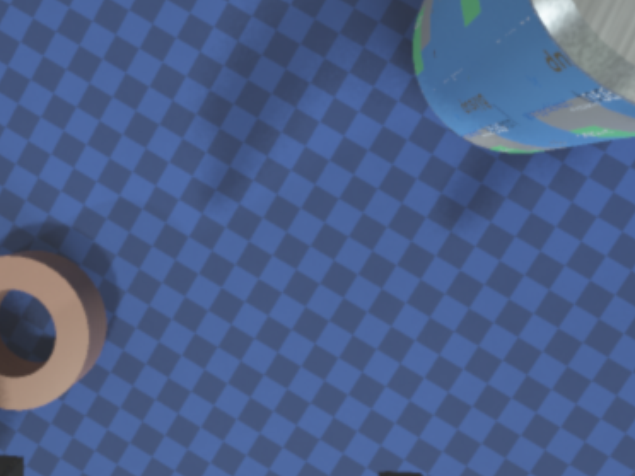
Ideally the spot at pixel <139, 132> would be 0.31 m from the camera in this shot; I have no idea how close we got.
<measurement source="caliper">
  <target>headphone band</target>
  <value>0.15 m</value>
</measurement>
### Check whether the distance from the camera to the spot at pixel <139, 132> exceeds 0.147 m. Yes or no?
Yes

